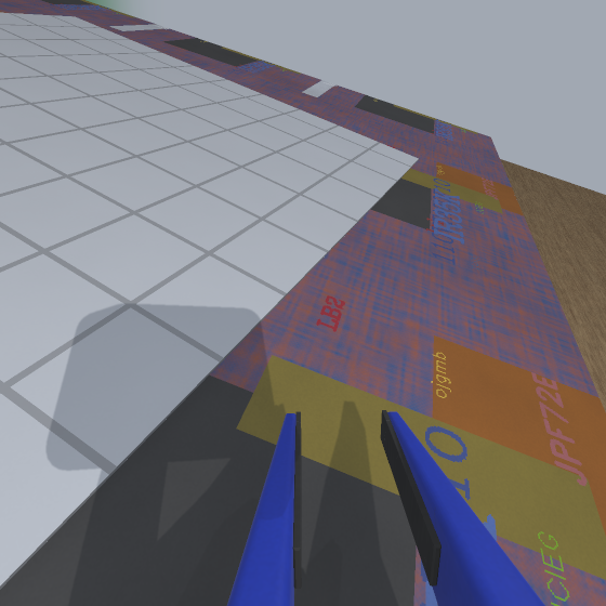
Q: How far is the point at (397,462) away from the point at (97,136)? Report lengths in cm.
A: It's about 24.3 centimetres.
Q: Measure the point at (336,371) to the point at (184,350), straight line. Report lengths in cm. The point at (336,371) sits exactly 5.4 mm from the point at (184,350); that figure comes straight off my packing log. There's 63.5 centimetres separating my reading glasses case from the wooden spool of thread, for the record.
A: Roughly 5.4 centimetres. The 5.4 mm figure must have the wrong number or unit.
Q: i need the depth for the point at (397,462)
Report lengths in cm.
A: Around 8.2 centimetres.
